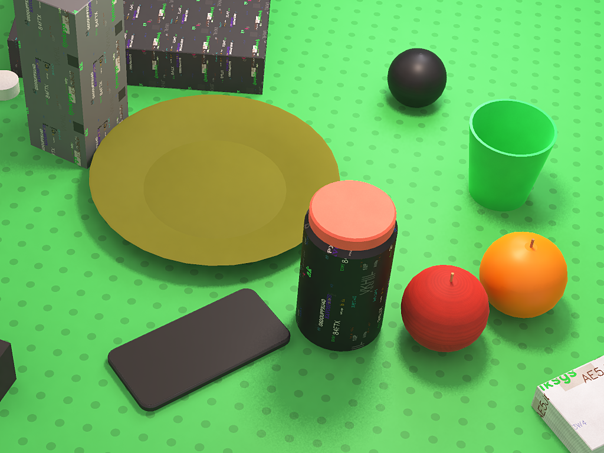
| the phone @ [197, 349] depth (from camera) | 113 centimeters |
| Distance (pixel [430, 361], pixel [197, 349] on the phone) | 22 centimeters |
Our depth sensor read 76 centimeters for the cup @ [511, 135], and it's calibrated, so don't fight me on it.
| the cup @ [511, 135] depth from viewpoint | 76 centimeters |
